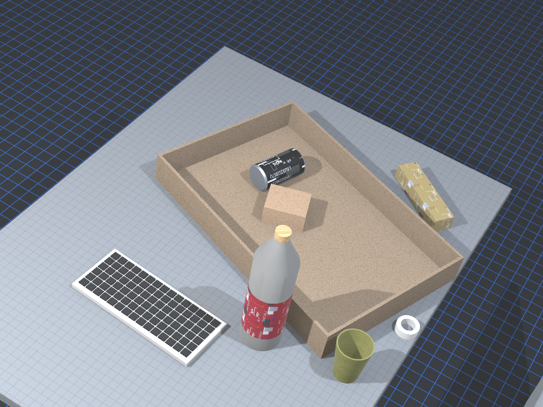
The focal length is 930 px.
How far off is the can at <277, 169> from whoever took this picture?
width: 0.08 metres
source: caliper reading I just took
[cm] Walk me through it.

Physical size ~ 8.0 cm, as given
Edge pixels: (271, 157), (283, 182)
Size in the image = sqrt((283 - 271)**2 + (182 - 157)**2) = 28 px
Depth = focal length * physical size / size in the image = 930 * 8.0 / 28 = 265.7 cm
